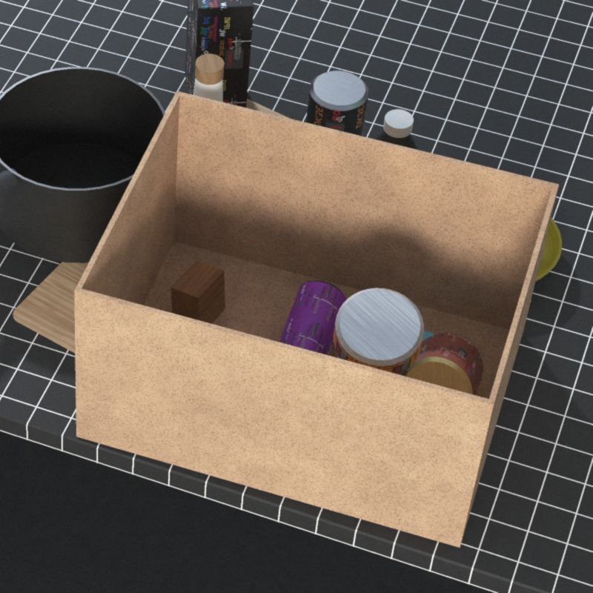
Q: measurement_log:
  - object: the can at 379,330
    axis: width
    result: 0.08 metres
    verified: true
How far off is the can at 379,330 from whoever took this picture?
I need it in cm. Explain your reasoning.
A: True size ≈ 8.0 cm (as stated)
Edges: (336, 316), (422, 339)
Size in pixels = √((422 − 336)² + (339 − 316)²) = 89 px
Focal length ≈ 1940 px
Depth = focal length × true size ÷ size in pixels = 1940 × 8.0 ÷ 89 = 174.4 cm
